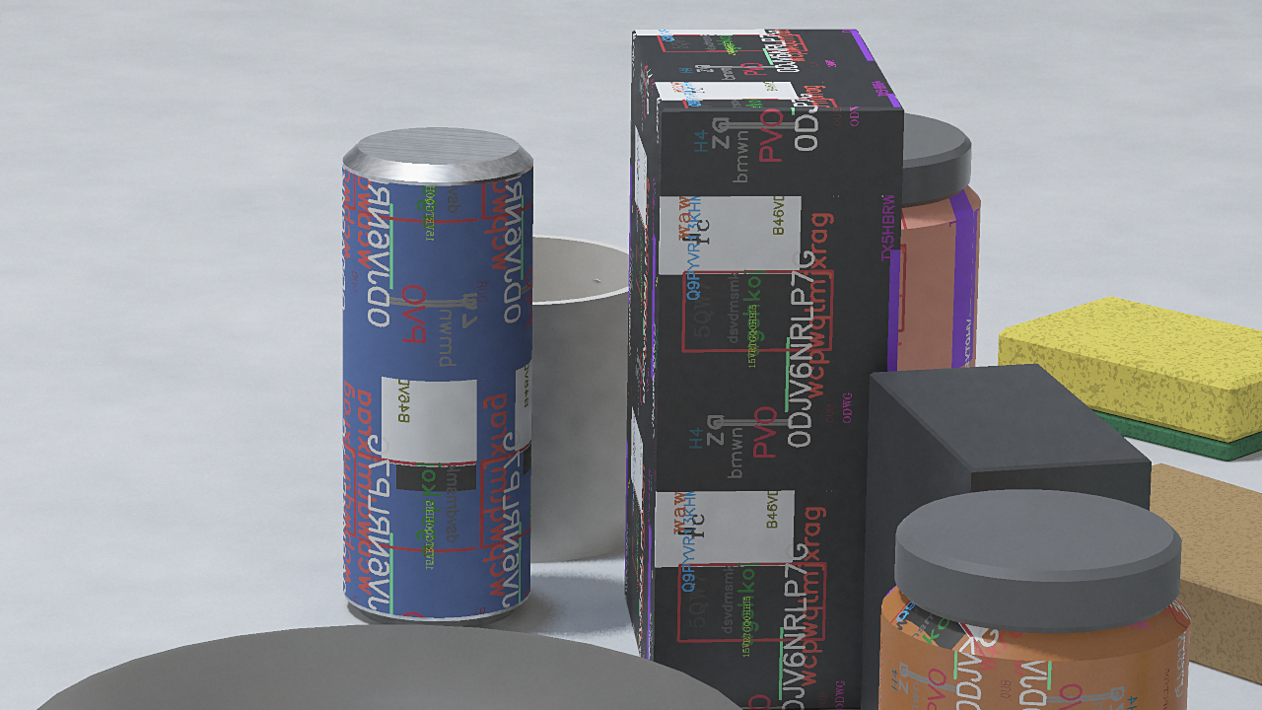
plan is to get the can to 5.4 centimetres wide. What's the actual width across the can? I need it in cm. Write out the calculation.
Distance ≈ 140.6 cm
Endpoints: (343, 377), (531, 377)
Size in pixels = 531 − 343 = 188 px
Focal length ≈ 5050 px
Physical size = distance × size in pixels / focal length = 140.6 × 188 / 5050 = 5.2 cm
